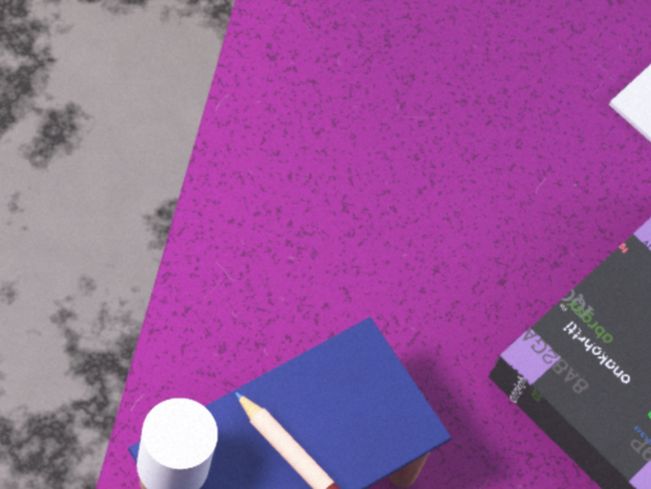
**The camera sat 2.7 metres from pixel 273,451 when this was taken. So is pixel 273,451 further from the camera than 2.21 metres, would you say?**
Yes

